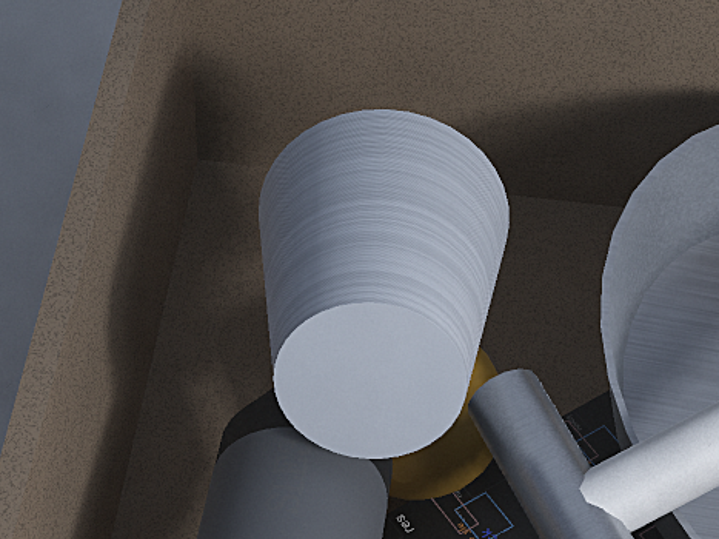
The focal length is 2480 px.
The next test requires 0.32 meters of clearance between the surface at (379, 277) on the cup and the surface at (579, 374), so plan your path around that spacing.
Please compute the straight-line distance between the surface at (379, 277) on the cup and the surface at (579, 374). approximately 0.23 meters
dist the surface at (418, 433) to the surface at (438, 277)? approximately 0.05 meters
